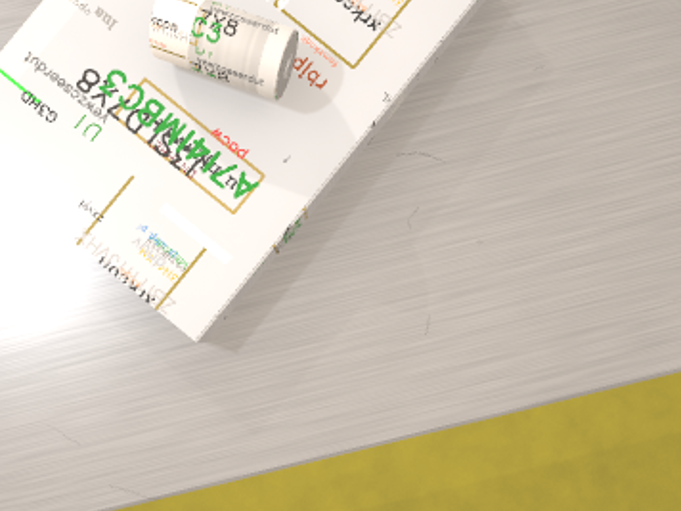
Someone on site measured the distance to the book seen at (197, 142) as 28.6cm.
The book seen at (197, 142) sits 28.6cm from the camera.
